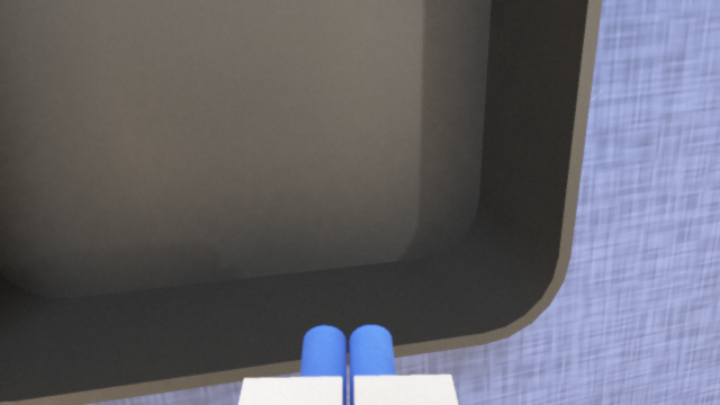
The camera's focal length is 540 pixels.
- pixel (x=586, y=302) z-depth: 279 mm
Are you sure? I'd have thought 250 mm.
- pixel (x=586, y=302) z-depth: 279 mm
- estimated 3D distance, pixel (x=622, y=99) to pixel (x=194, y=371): 213 mm
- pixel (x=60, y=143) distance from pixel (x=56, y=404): 91 mm
